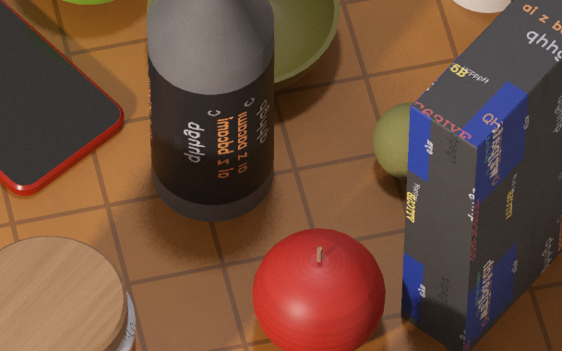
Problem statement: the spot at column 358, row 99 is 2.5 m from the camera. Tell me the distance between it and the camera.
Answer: 2.5 m
